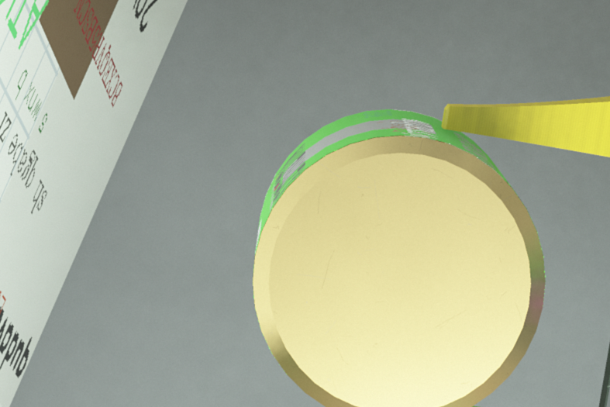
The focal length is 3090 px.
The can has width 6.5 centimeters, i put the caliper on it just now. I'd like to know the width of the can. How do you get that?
Actual size ≈ 6.5 cm, as given
Answer: 6.5 cm
